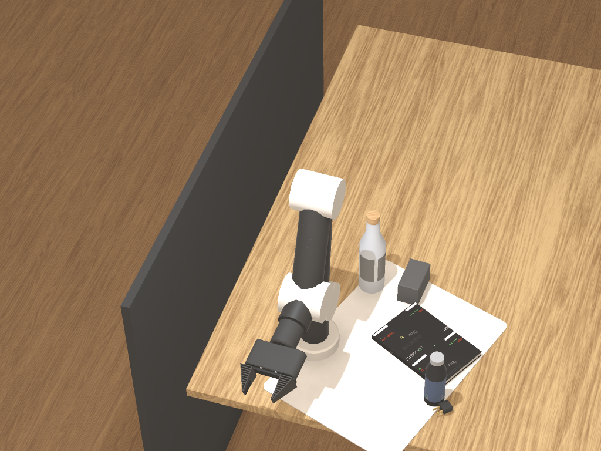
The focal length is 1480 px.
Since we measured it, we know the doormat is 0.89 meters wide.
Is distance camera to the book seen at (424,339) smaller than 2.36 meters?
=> no
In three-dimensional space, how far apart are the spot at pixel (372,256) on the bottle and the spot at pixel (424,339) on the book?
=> Somewhere around 0.22 meters.
